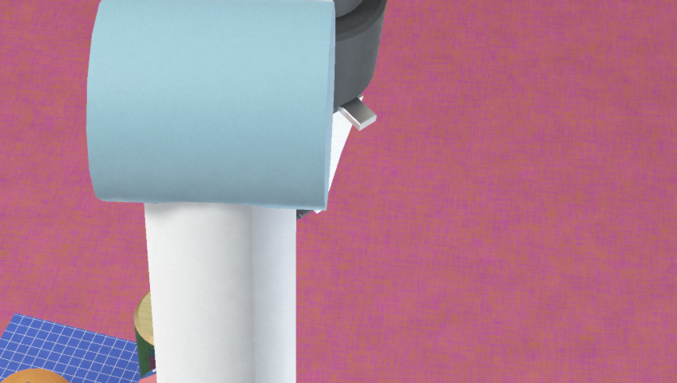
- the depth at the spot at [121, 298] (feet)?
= 7.8
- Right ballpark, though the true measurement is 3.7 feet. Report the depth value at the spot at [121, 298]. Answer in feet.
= 3.7
